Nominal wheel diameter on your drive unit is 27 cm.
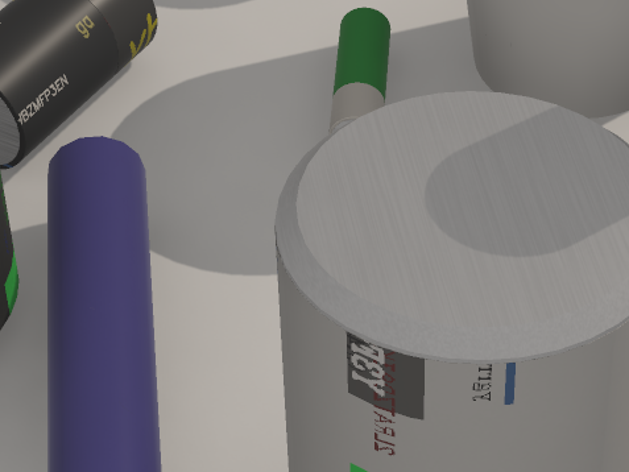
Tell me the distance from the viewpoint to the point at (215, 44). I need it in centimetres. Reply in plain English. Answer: The camera sees the point at (215, 44) at a depth of 60.9 cm.
